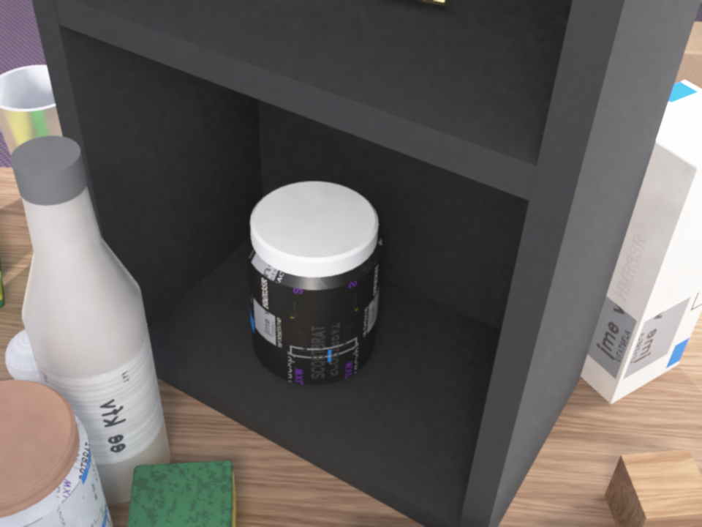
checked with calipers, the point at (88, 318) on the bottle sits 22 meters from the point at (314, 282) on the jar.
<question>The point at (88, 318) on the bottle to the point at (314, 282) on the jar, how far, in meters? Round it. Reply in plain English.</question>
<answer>I think there's been a mix-up: it looks like 0.14 meters, not 22 meters.</answer>
